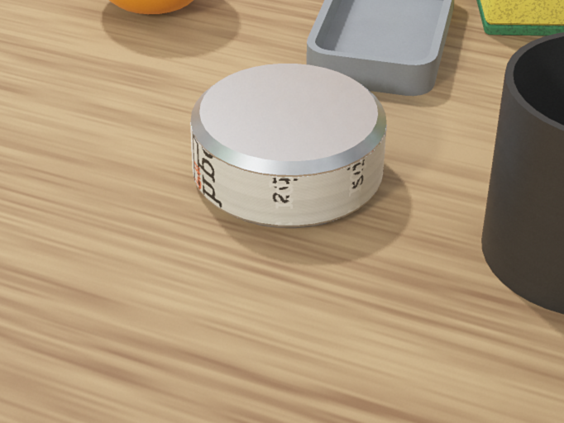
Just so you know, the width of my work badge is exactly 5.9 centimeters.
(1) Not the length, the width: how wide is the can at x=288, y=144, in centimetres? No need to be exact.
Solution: around 8 centimeters
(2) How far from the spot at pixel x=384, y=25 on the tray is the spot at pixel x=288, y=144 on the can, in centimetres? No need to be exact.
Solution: around 17 centimeters
